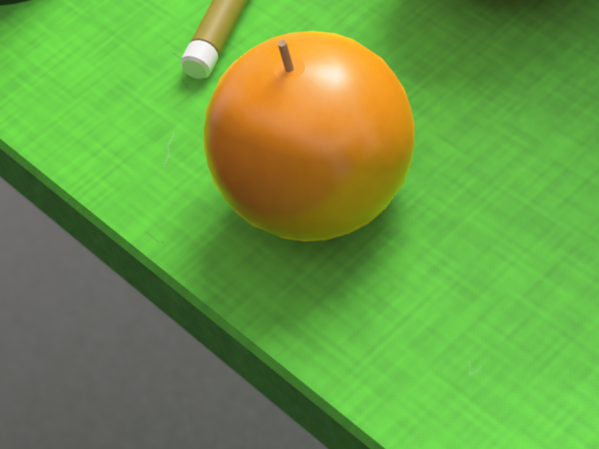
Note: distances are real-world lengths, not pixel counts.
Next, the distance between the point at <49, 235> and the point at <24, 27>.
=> 115.3 cm
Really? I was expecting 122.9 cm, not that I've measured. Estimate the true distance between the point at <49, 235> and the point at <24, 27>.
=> 115.3 cm
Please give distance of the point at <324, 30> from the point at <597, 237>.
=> 12.6 cm
